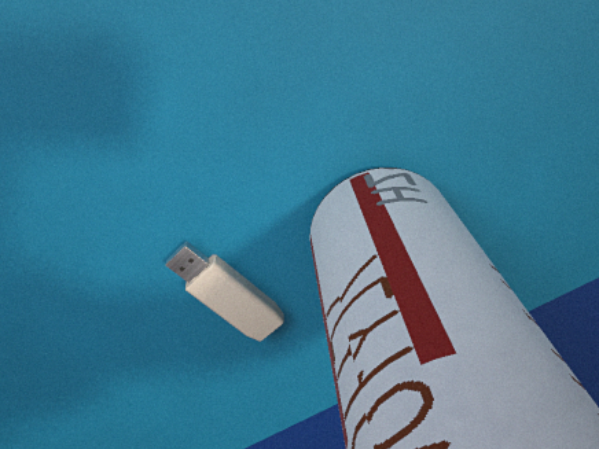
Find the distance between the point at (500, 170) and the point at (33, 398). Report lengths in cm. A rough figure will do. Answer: 22 cm.
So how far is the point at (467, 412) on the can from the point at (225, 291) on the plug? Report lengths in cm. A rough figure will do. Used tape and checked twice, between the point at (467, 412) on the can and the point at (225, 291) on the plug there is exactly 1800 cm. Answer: About 13 cm, going by the photo. Is 1800 cm a typo?
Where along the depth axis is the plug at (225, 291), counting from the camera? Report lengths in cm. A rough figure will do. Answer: 20 cm.
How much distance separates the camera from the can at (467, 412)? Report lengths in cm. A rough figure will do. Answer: 9 cm.
